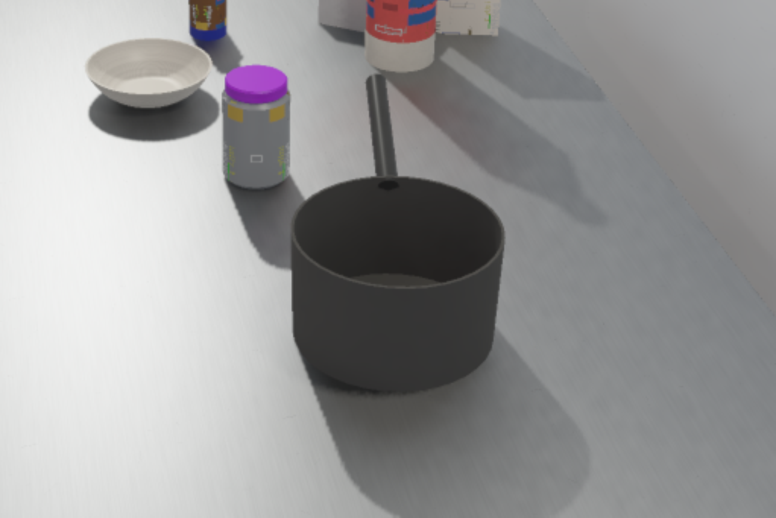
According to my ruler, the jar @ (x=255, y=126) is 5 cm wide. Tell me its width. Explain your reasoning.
Physical span = 5.0 cm, as given
No estimate is needed, so the answer is 5.0 cm.
